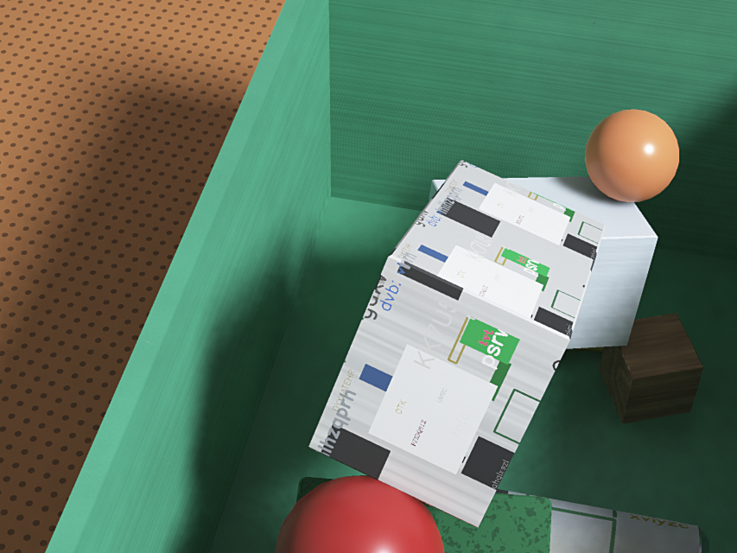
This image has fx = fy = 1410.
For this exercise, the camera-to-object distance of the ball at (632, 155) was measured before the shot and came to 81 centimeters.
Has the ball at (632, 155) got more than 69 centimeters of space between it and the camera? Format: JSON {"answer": true}
